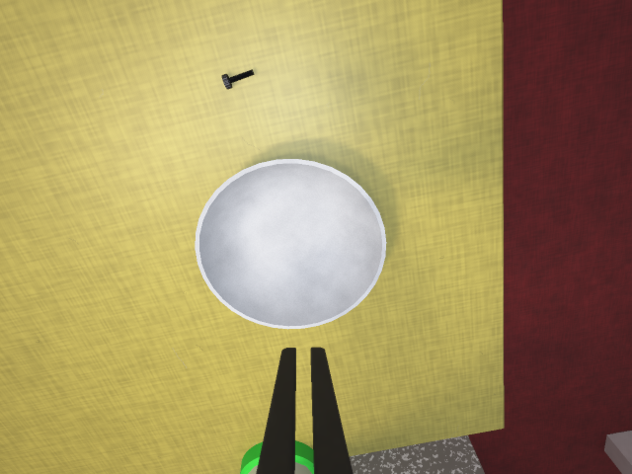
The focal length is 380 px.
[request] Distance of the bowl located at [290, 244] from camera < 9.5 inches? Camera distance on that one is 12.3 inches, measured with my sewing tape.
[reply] No
